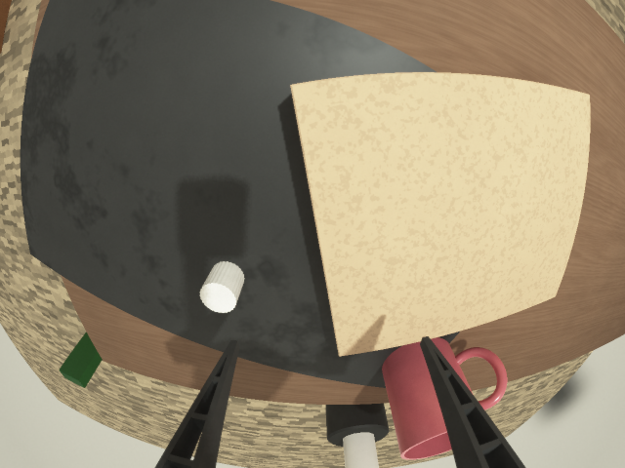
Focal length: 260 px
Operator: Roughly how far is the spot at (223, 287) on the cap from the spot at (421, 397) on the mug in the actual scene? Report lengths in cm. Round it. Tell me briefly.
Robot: Estimated: 18 centimeters.
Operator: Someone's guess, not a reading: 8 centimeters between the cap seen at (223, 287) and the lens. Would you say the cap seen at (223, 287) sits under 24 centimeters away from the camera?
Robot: yes
